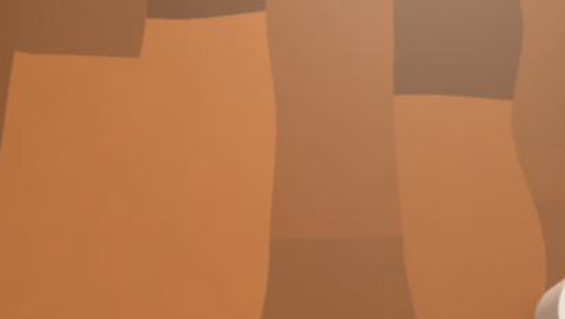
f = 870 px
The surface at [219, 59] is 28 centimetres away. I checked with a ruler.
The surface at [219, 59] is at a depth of 28 centimetres.
